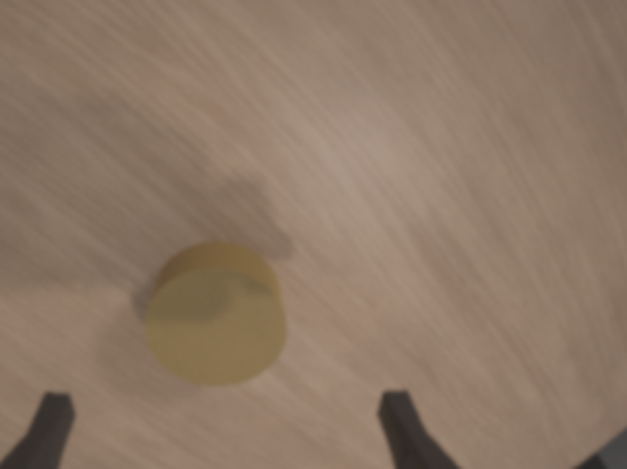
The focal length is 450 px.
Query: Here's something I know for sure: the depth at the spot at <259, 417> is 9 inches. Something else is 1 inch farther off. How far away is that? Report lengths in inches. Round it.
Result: 10 inches.
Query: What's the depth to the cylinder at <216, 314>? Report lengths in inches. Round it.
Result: Approximately 7 inches.
